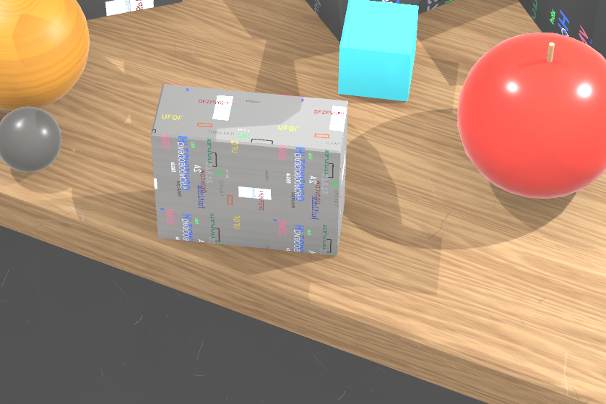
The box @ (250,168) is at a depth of 0.861 m.
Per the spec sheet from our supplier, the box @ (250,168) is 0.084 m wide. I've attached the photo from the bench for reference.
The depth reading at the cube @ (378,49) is 0.922 m.
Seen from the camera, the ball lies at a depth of 0.895 m.
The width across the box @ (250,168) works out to 0.084 m.
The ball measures 0.03 m across.
